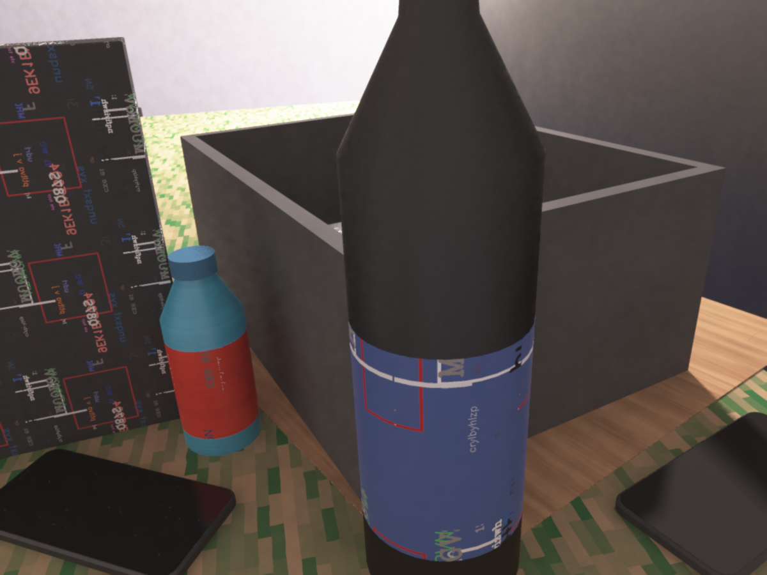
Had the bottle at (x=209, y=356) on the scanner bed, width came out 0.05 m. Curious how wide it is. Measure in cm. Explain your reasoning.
True span = 5.0 cm (given)
There's nothing to calculate: the width is 5.0 cm.
